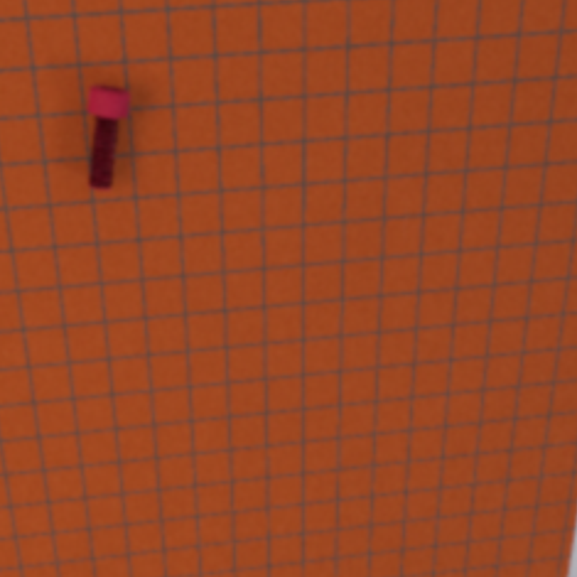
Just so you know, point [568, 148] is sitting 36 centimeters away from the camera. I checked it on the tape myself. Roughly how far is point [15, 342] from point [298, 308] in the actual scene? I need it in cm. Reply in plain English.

Straight line: 10 centimeters.

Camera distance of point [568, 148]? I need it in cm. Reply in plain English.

That's 36 centimeters.

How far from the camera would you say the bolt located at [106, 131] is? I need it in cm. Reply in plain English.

31 centimeters from the camera.

